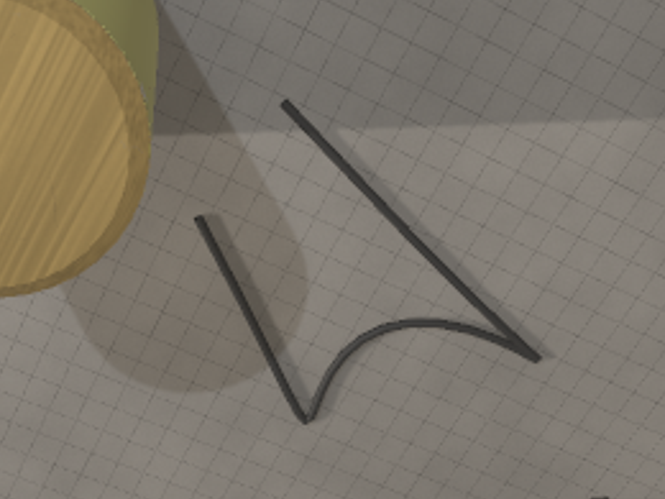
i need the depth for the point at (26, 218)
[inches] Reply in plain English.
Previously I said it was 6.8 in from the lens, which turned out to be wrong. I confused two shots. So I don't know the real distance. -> It's roughly 8.1 in from the lens.
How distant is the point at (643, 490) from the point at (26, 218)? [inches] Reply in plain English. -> Around 11 in, point to point.
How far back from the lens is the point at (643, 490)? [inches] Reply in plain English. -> The camera is 15.8 in from the point at (643, 490).
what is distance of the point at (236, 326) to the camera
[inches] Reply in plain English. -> Roughly 14 in.
